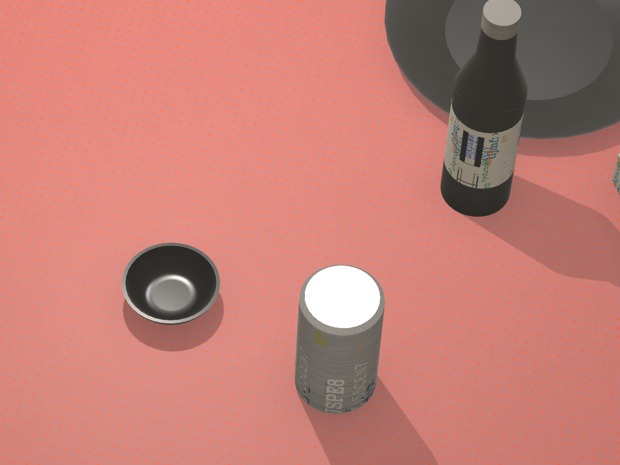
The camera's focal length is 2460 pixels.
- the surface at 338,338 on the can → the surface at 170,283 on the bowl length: 0.21 m
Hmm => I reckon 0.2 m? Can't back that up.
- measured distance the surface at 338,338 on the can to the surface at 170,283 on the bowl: 0.21 m
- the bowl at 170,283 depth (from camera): 2.04 m
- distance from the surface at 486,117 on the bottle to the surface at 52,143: 0.39 m
